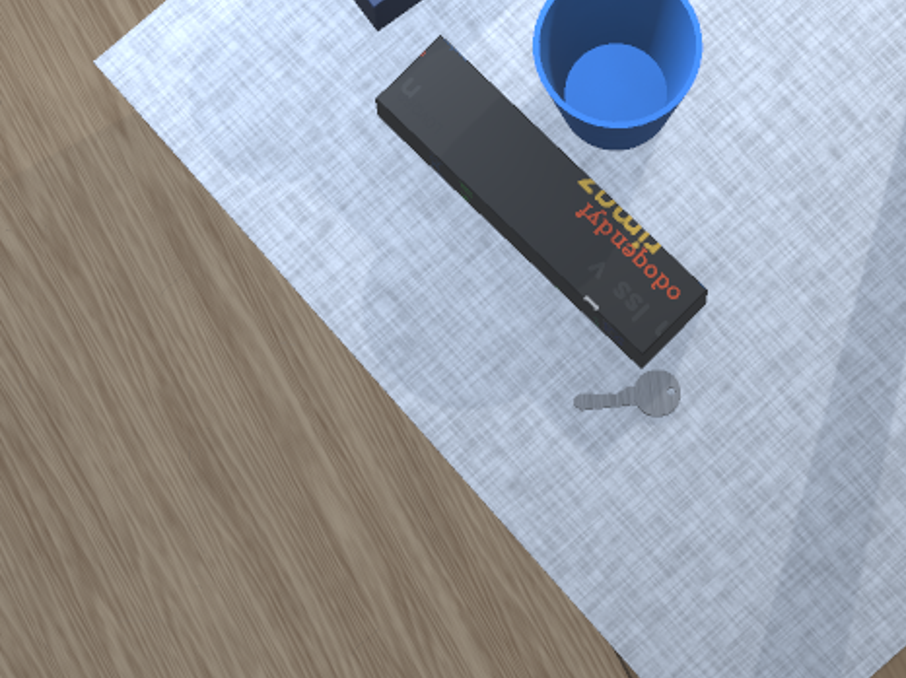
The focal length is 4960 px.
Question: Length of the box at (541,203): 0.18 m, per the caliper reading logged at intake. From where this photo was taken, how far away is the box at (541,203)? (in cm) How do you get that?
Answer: Real span ≈ 18.0 cm (your figure)
Edges: (405, 70), (678, 333)
Span in pixels = √((678 - 405)² + (333 - 70)²) = 379 px
Distance = focal length · real span / span in pixels = 4960 · 18.0 / 379 = 235.6 cm
